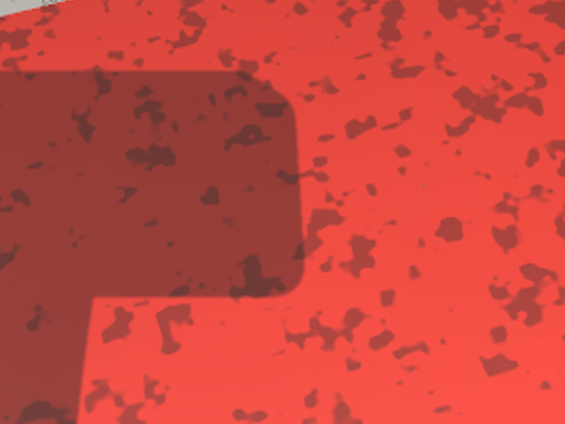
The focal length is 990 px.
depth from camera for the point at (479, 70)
291 millimetres.
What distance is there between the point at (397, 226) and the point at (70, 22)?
124 millimetres.
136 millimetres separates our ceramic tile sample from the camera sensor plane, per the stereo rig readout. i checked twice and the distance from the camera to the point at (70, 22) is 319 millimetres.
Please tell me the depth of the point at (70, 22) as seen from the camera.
319 millimetres.
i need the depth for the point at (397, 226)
264 millimetres.
